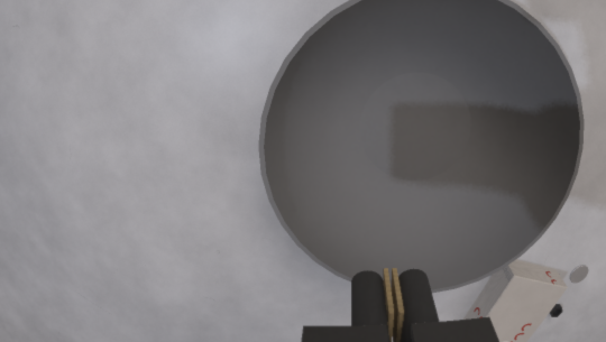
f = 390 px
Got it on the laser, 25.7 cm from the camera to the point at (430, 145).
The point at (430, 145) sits 25.7 cm from the camera.
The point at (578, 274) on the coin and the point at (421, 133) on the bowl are 22 cm apart.
